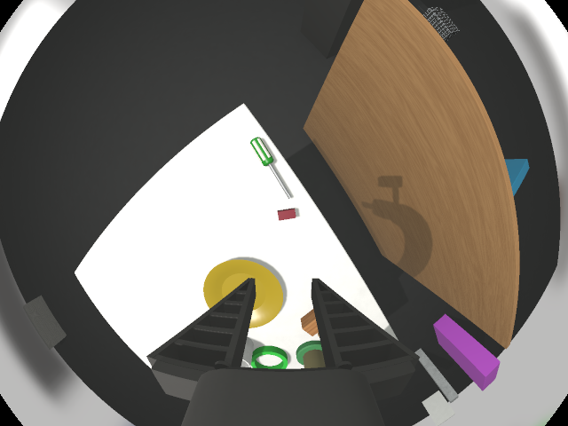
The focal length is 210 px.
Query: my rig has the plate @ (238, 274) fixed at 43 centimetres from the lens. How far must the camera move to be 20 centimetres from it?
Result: 23 centimetres
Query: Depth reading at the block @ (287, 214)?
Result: approximately 39.8 centimetres
